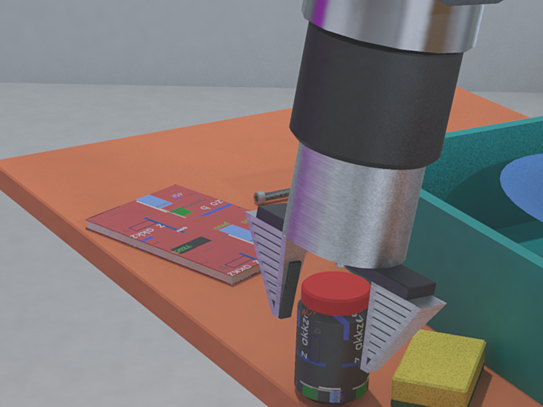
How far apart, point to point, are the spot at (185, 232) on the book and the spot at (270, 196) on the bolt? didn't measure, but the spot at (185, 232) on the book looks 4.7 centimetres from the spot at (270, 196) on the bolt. 14.2 centimetres
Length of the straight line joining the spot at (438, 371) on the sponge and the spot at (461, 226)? 14 centimetres
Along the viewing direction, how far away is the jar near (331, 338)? 117.9 centimetres
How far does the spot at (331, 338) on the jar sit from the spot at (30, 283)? 211.3 centimetres
